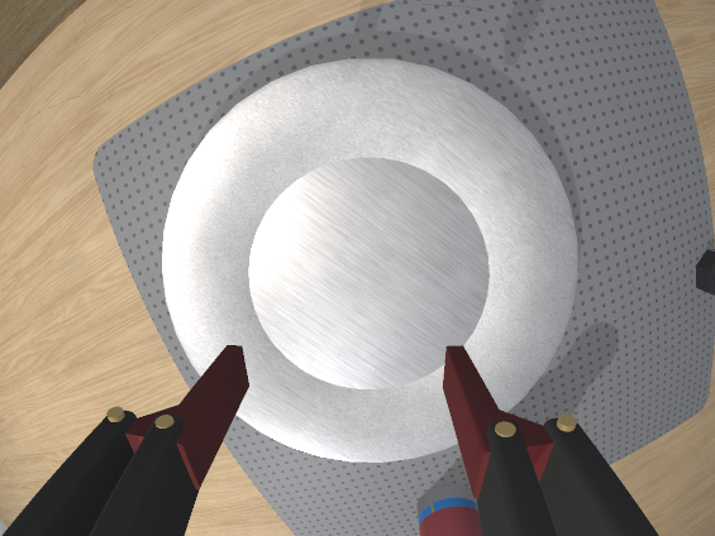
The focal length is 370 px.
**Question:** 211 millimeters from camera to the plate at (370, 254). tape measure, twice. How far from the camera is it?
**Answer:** 211 millimeters

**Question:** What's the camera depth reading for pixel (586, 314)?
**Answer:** ~217 millimeters

